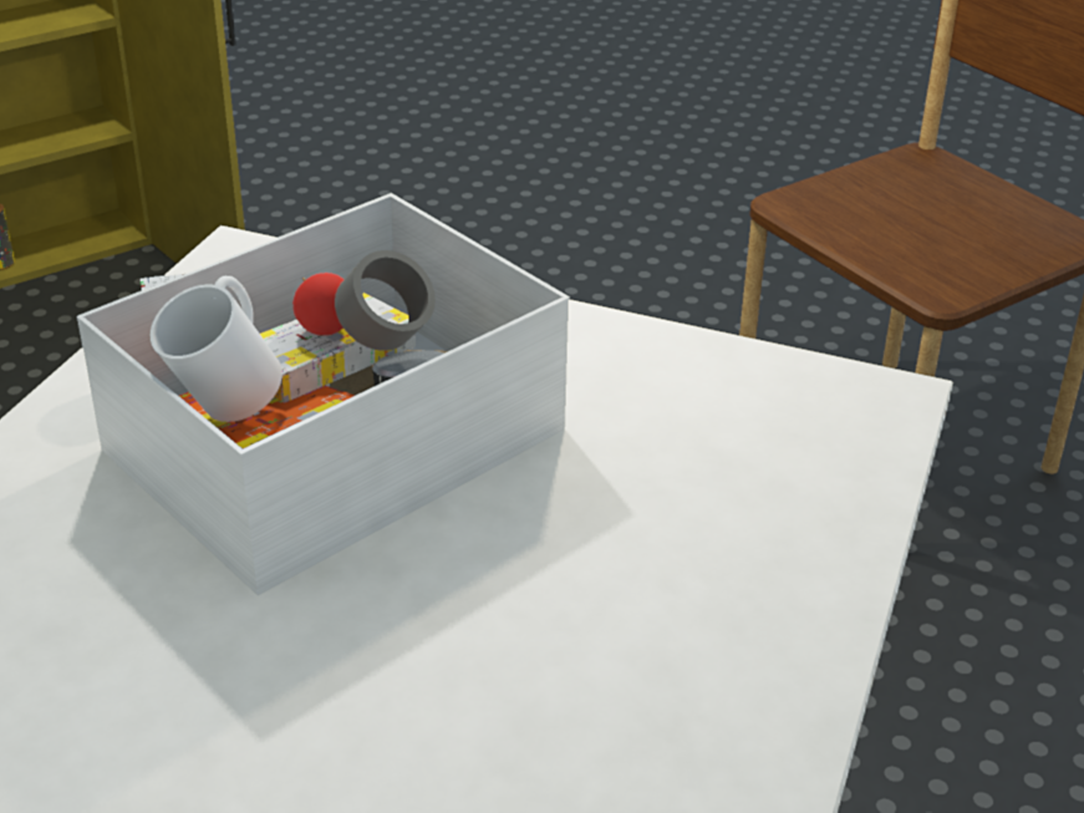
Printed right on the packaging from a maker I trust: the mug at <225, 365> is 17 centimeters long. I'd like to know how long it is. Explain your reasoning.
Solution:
Actual size ≈ 17.0 cm, as given
There's nothing to calculate: the length is 17.0 cm.
